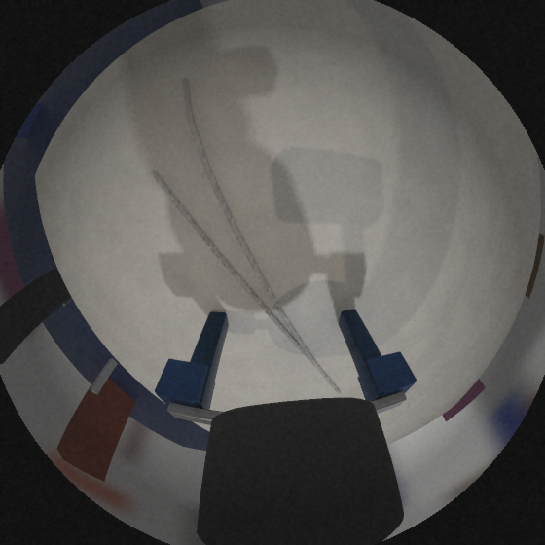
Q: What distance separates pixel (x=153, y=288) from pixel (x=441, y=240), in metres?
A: 0.242 m
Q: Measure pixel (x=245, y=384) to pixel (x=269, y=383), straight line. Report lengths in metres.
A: 0.026 m
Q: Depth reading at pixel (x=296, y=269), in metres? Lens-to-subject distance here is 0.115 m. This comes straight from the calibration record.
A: 0.115 m
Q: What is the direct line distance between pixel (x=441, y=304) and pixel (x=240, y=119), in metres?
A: 0.239 m
